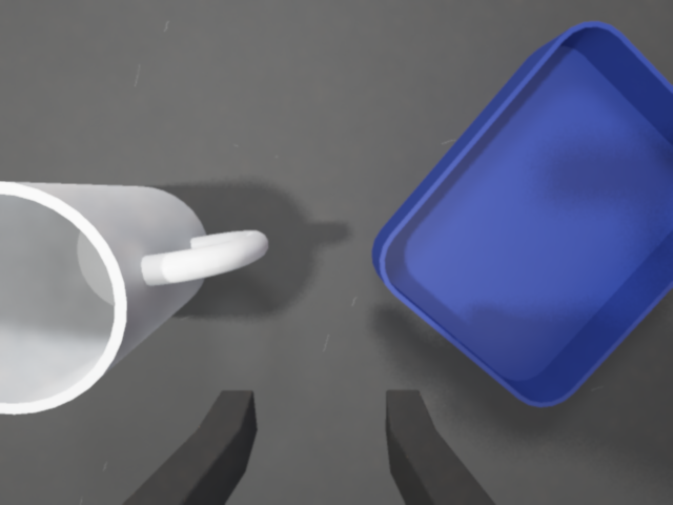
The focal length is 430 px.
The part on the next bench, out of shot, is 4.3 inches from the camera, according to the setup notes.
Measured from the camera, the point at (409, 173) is 8.7 inches away.
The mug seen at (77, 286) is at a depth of 8.1 inches.
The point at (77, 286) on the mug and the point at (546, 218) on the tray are 9.5 inches apart.
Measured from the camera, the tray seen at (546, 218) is 8.9 inches away.
